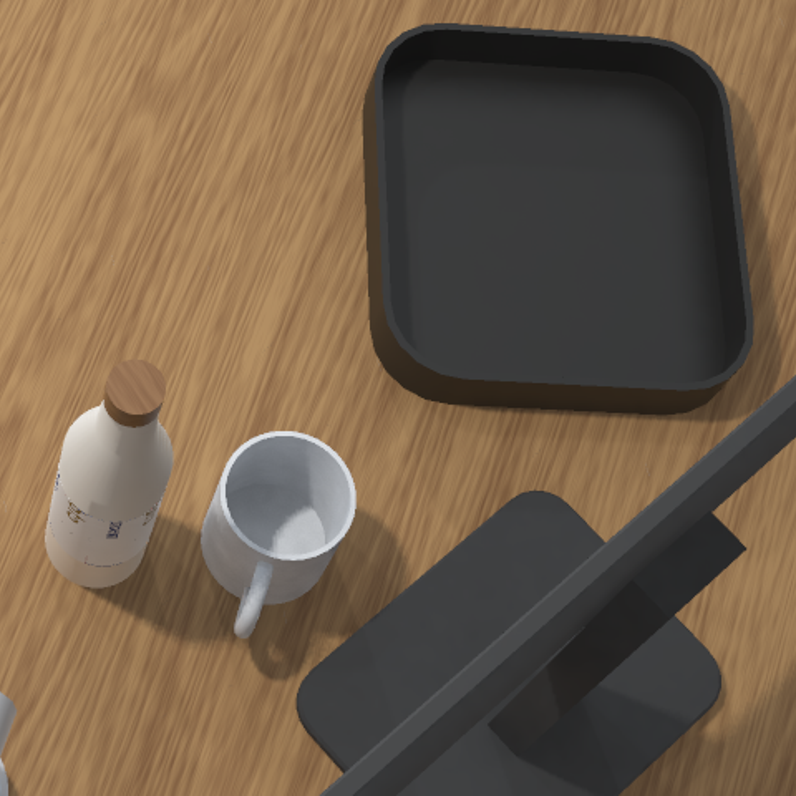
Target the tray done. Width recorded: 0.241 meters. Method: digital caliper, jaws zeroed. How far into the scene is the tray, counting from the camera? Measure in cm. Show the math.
Real span = 24.1 cm, as given
Endpoints: (367, 218), (742, 218)
Span in pixels = 742 - 367 = 375 px
Focal length ≈ 2190 px
Distance = focal length × real span / span in pixels = 2190 × 24.1 / 375 = 140.7 cm
